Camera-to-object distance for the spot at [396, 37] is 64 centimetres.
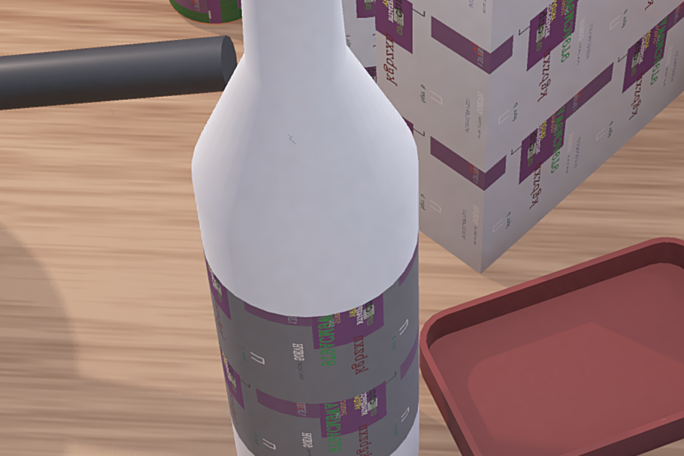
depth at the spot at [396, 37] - 64 centimetres
